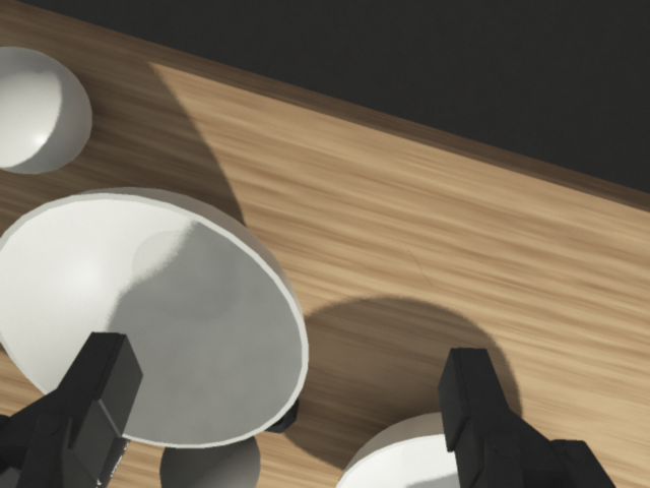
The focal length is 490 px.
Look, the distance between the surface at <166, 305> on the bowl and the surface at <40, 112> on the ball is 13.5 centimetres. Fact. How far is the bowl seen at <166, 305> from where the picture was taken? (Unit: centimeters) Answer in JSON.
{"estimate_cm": 29.6}

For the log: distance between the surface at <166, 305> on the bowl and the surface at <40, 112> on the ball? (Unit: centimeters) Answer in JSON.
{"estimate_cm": 13.5}

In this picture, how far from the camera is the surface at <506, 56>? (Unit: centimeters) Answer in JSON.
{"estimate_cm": 99.9}

